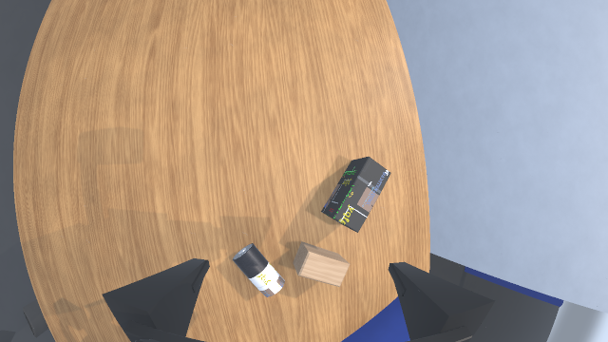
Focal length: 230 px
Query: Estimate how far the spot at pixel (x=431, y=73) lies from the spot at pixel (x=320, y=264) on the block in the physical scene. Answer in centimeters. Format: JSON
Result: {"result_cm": 71.5}
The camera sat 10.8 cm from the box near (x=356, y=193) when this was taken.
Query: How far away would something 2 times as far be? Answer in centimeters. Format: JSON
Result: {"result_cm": 21.6}
